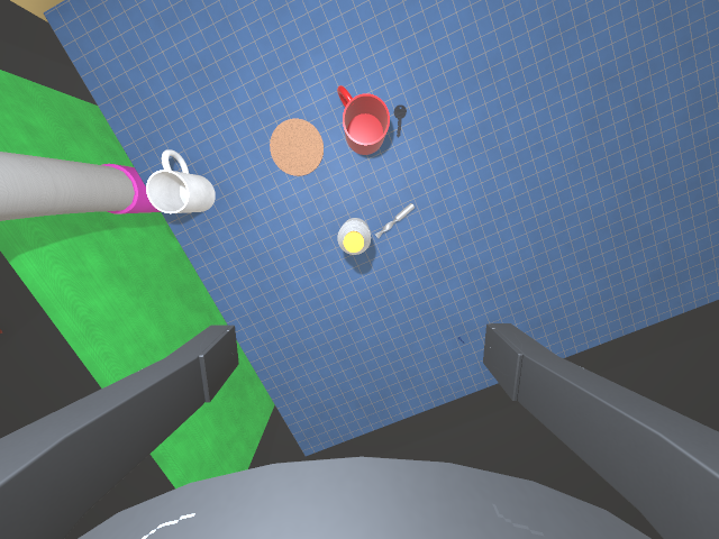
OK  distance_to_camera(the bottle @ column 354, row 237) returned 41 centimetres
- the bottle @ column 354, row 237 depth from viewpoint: 41 centimetres.
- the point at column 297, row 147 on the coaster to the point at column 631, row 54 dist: 60 centimetres.
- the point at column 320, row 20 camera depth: 49 centimetres.
